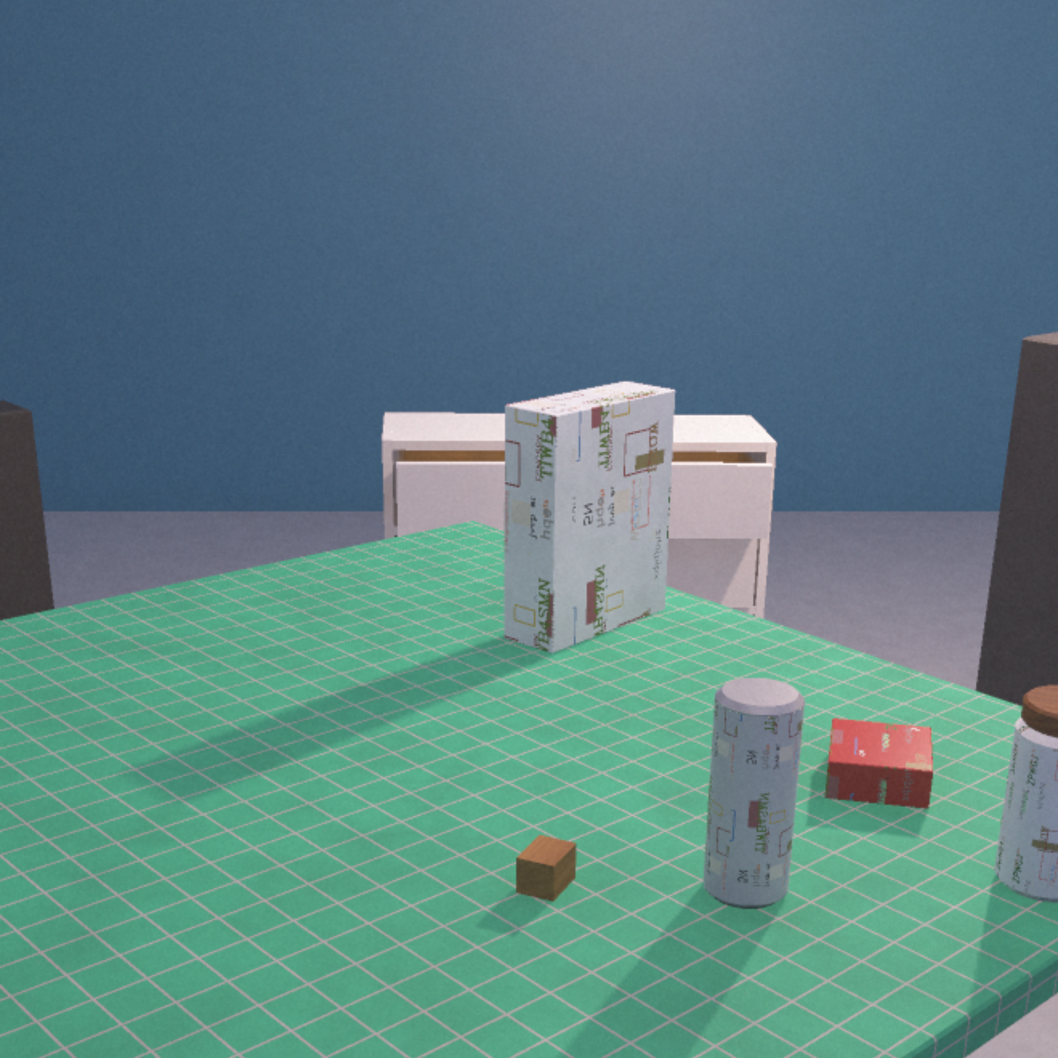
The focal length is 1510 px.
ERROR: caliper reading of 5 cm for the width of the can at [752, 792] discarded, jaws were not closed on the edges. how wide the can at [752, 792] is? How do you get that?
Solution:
Depth ≈ 90.1 cm
Edge pixels: (708, 790), (795, 796)
Span in the image = √((795 - 708)² + (796 - 790)²) = 87 px
True span = depth · span in the image / focal length = 90.1 · 87 / 1510 = 5.2 cm
